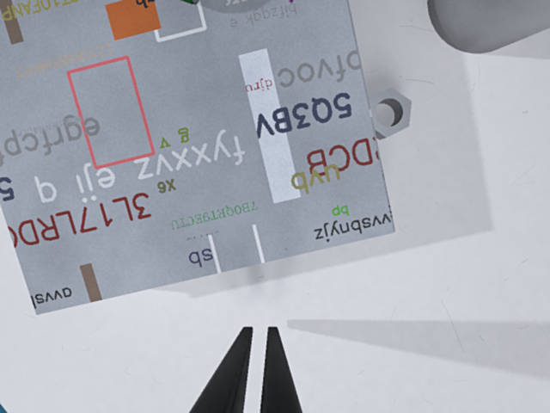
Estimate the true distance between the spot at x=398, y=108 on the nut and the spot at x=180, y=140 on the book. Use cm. 9.9
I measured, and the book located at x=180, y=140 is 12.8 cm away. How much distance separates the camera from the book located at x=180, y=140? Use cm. 12.8
